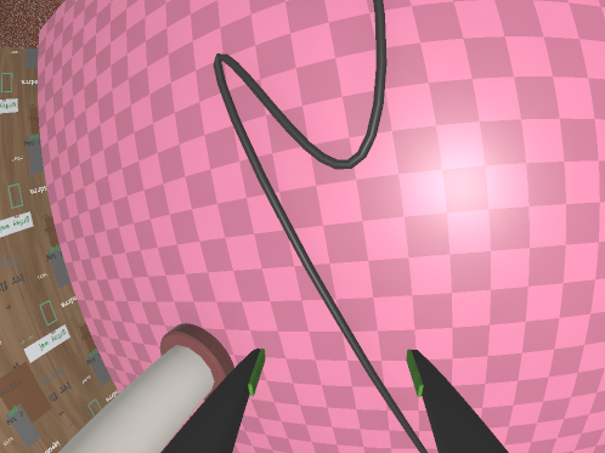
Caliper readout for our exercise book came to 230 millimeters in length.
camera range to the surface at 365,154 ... 203 millimeters
